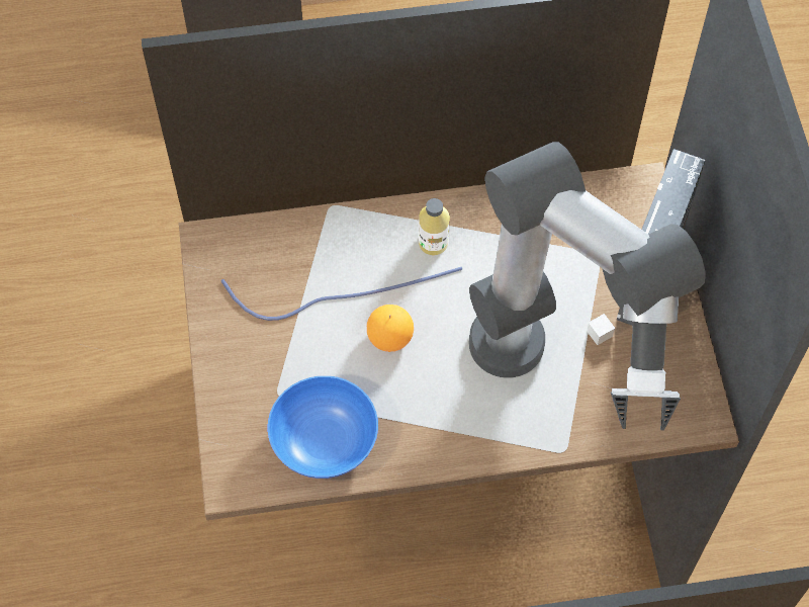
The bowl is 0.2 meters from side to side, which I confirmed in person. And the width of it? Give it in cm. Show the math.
Real size ~ 20.0 cm, as given
No estimate is needed, so the answer is 20.0 cm.
